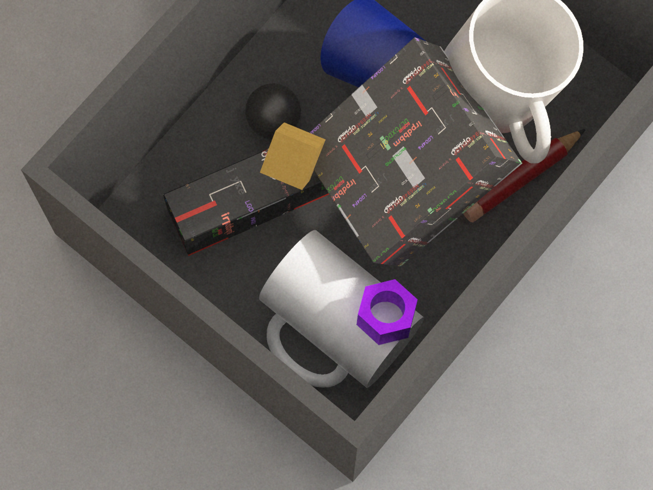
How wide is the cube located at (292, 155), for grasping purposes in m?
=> 0.04 metres.
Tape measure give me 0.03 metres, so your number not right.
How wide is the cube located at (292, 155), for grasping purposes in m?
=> 0.03 metres.
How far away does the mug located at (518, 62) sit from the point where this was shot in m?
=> 1.19 metres.
